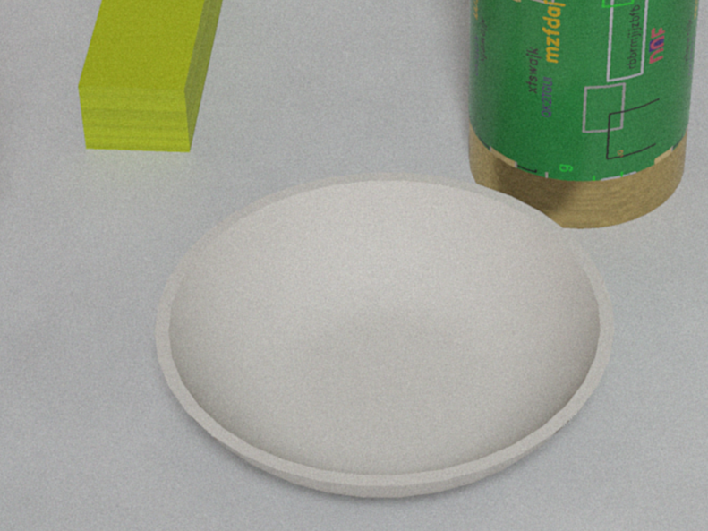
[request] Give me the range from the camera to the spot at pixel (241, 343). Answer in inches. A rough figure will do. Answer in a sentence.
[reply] Relative to the camera, the spot at pixel (241, 343) sits at a depth of 22 inches.
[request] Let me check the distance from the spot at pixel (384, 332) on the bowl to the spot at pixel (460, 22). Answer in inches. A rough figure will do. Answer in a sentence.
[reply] The segment joining the spot at pixel (384, 332) on the bowl and the spot at pixel (460, 22) has a length of 5 inches.
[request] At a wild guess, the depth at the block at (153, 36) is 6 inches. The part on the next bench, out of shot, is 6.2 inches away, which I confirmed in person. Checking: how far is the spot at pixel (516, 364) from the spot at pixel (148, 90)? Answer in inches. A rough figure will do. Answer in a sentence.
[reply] A string stretched from the spot at pixel (516, 364) to the spot at pixel (148, 90) would measure 5 inches.
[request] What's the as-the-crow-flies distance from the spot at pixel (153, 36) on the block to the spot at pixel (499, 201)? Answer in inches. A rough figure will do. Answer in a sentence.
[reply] The spot at pixel (153, 36) on the block and the spot at pixel (499, 201) are 4 inches apart.
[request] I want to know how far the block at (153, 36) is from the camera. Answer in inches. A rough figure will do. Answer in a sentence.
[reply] The block at (153, 36) is at a depth of 24 inches.
